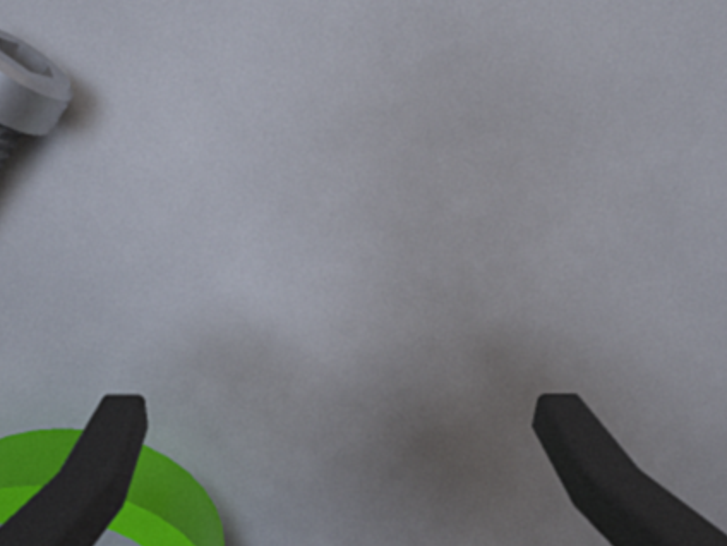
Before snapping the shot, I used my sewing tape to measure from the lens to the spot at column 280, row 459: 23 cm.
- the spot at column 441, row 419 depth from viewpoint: 23.3 cm
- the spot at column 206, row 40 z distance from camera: 16.3 cm
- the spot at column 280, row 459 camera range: 23 cm
